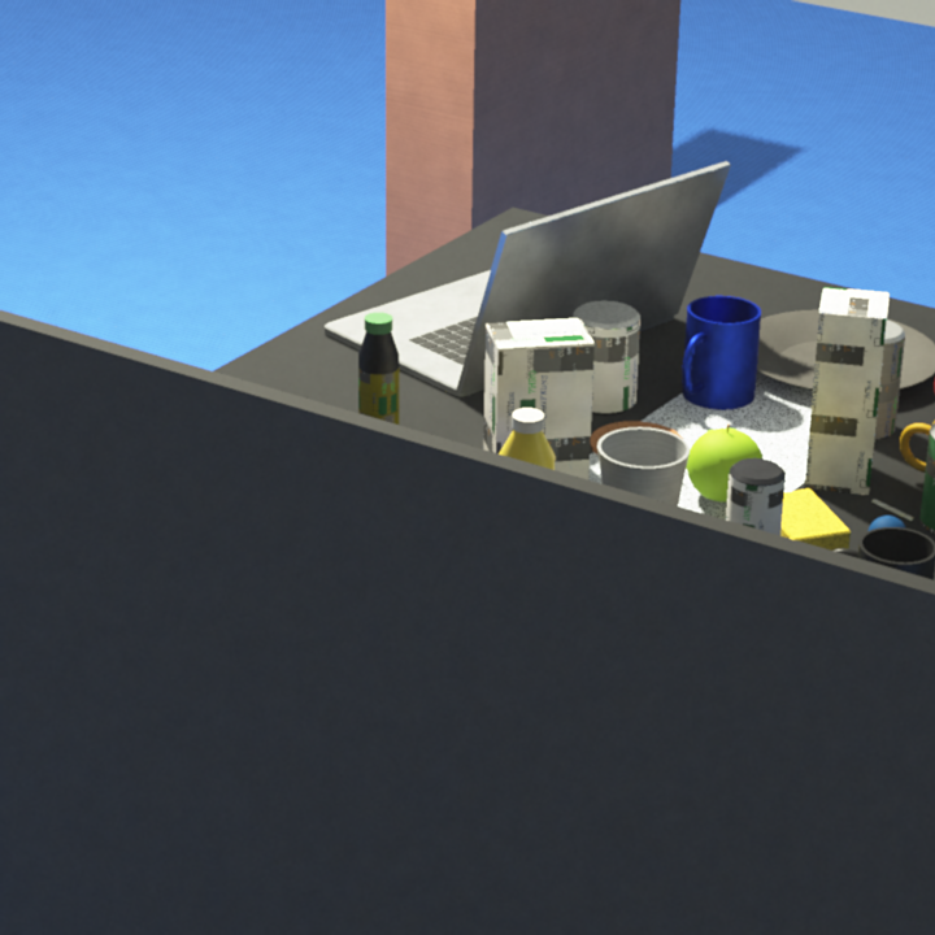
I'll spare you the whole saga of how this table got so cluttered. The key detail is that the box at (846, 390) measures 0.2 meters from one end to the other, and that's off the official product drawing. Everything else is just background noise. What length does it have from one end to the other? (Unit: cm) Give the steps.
True size = 20.0 cm (as stated)
So the length is 20.0 cm.
